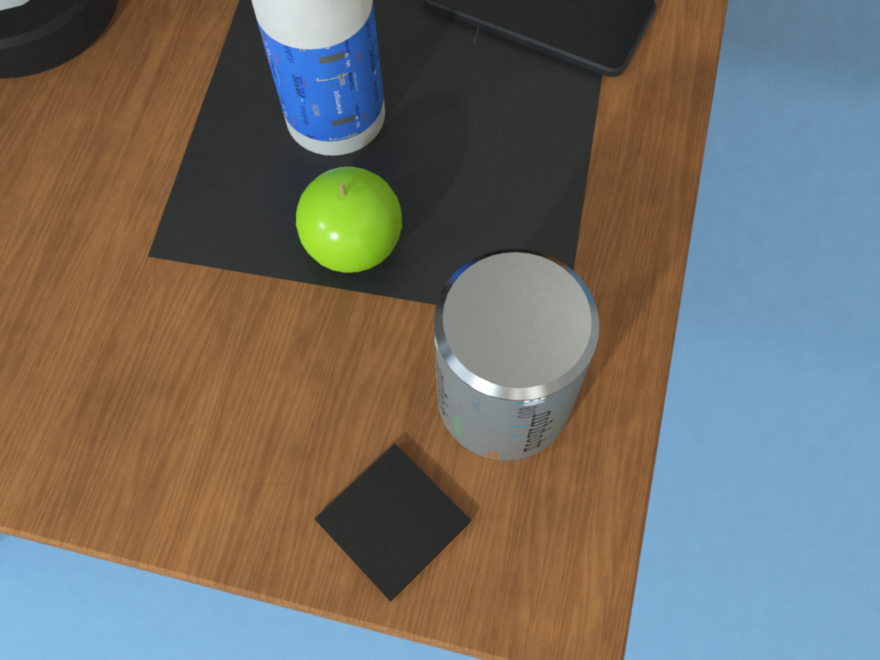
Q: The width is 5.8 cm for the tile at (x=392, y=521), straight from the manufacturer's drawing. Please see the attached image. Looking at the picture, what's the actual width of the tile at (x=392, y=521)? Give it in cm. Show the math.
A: Real size = 5.8 cm (as stated)
No estimate is needed, so the answer is 5.8 cm.
